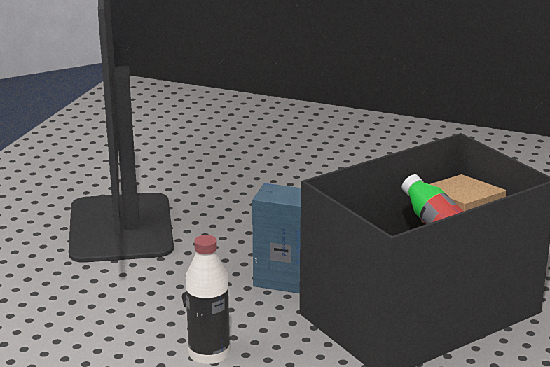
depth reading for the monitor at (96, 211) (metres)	1.93
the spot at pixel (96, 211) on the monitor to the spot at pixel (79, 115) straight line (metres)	0.46
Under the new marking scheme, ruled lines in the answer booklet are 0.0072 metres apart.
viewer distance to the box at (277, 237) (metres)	1.68
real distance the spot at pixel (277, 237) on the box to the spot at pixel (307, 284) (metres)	0.1
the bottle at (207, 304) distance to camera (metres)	1.5
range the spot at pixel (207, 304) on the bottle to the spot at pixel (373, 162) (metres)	0.33
